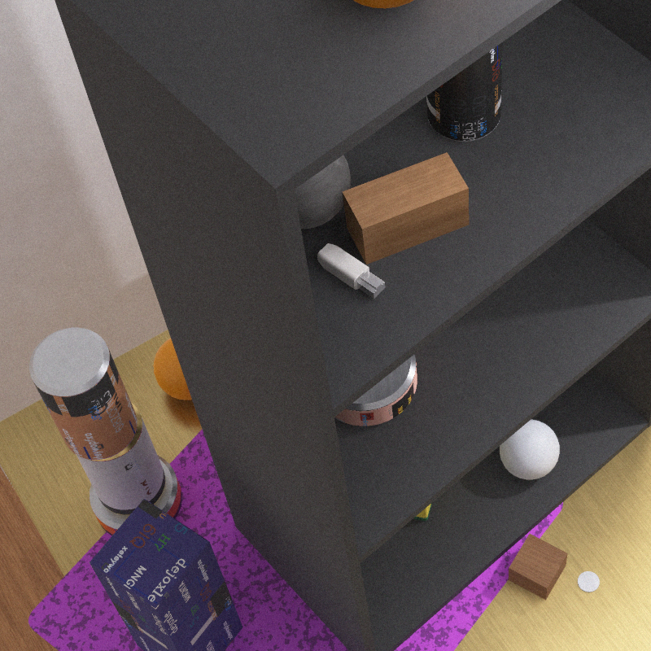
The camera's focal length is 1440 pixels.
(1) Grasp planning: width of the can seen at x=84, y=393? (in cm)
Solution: approximately 6.4 centimeters
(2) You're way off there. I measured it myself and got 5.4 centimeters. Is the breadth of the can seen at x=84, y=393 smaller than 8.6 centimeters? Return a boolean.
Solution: true
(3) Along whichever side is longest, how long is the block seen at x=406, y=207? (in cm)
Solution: approximately 7.1 centimeters
